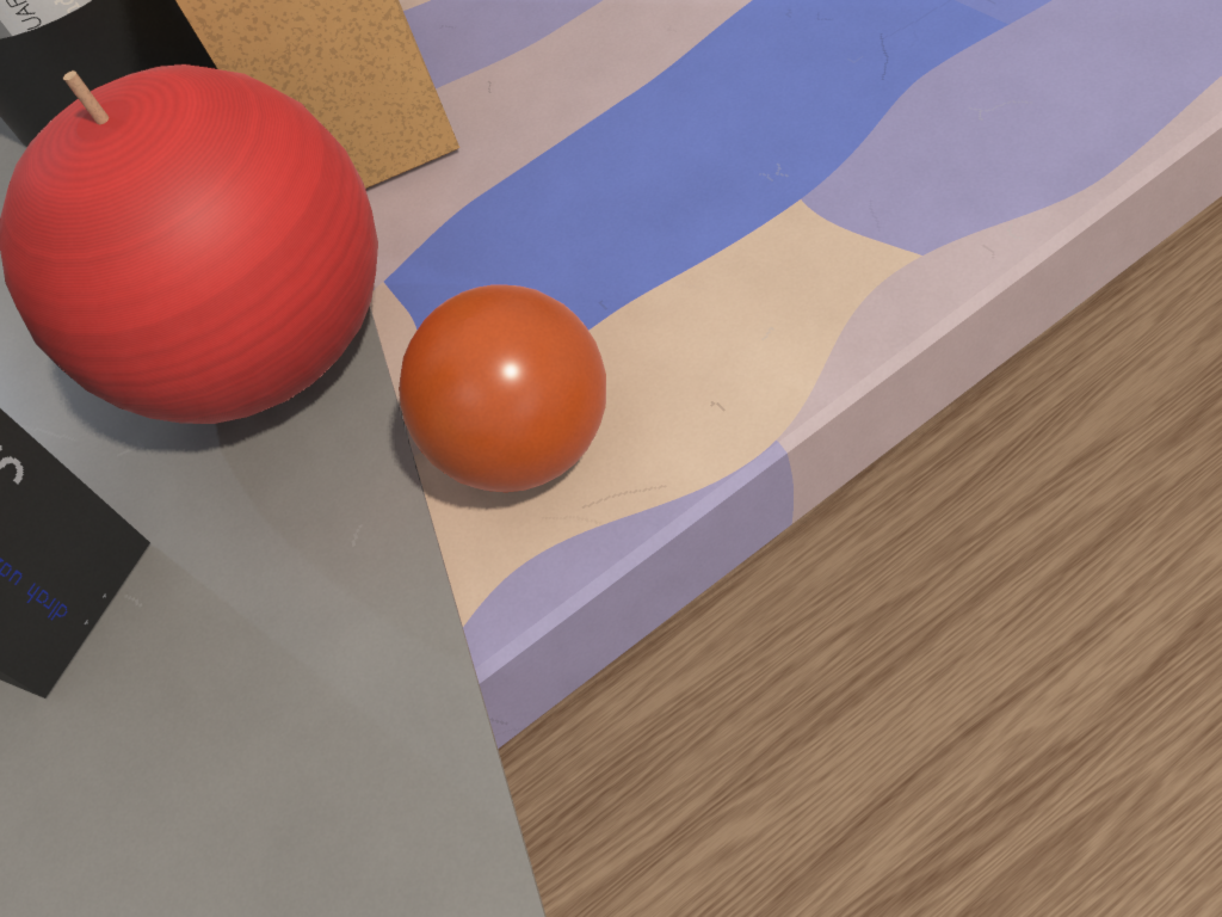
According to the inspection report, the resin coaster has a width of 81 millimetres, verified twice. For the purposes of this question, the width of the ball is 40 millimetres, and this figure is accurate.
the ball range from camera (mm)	212
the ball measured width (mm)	40
